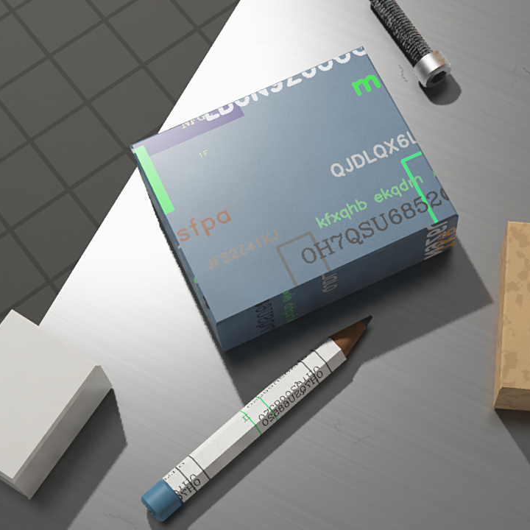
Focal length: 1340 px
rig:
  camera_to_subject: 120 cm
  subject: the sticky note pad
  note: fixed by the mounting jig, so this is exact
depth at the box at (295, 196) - 44 cm
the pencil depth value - 43 cm
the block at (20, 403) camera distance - 42 cm
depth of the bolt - 48 cm
